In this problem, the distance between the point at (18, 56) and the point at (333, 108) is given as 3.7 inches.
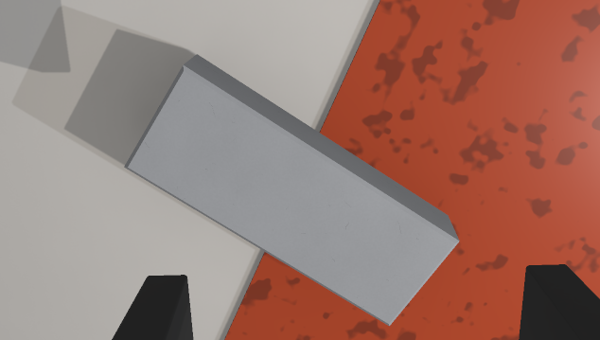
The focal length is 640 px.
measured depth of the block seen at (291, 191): 6.9 inches.
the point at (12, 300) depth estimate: 8.5 inches.
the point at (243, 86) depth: 7.2 inches.
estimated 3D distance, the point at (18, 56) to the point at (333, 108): 3.7 inches.
